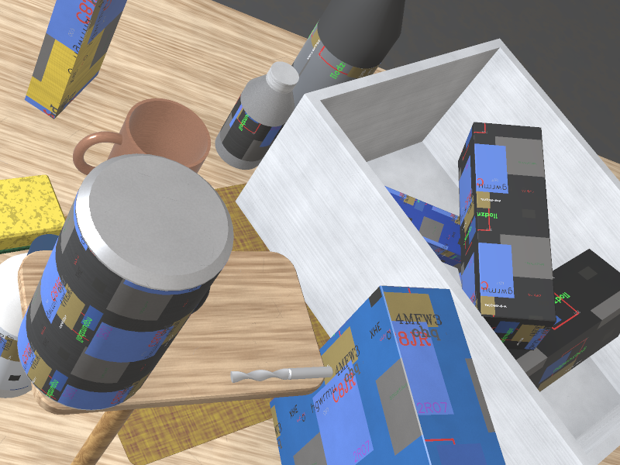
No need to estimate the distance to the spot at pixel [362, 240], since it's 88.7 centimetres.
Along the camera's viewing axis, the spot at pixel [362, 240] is 88.7 centimetres out.
